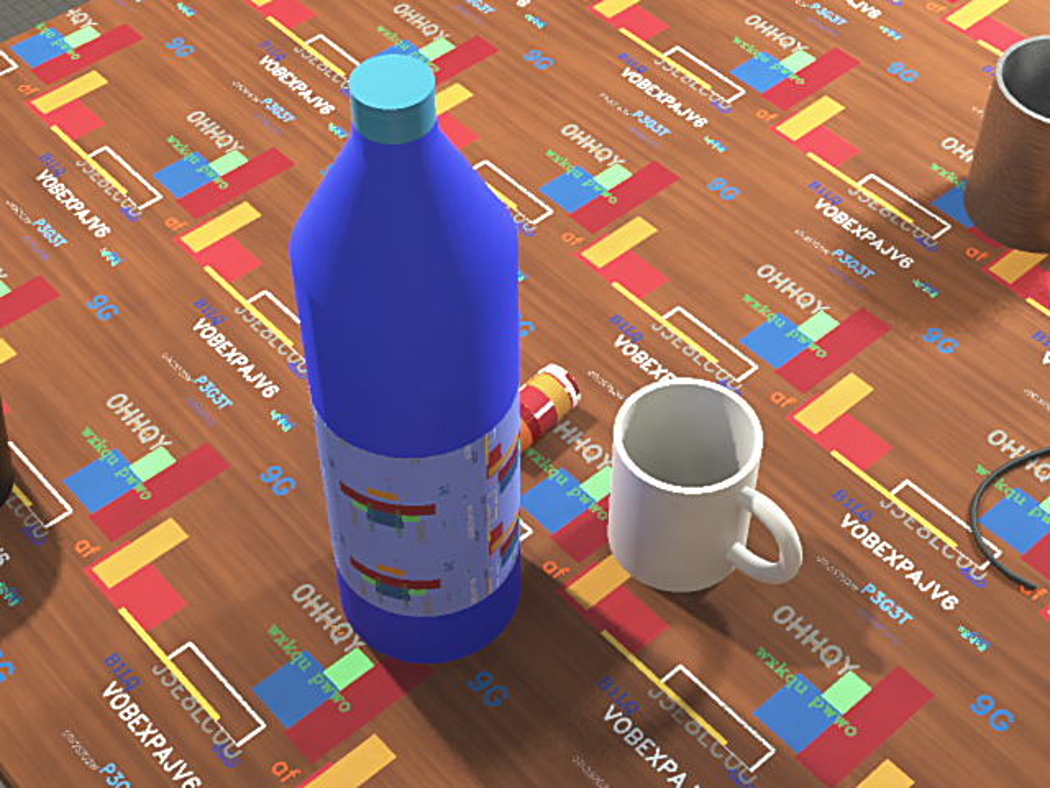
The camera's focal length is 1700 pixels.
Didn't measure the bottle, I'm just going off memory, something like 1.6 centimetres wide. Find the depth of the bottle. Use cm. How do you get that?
True size ≈ 8.4 cm
Edges: (305, 359), (517, 357)
Size in the image = √((517 − 305)² + (359 − 357)²) = 212 px
Depth = focal length × true size / size in the image = 1700 × 8.4 / 212 = 67.4 cm
